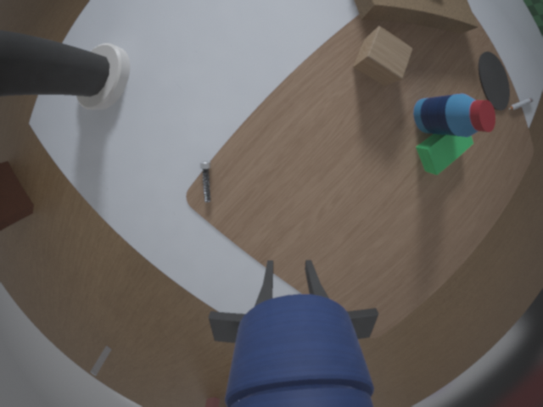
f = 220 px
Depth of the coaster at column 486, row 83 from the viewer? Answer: 18 cm
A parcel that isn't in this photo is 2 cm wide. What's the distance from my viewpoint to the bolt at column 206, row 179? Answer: 23 cm
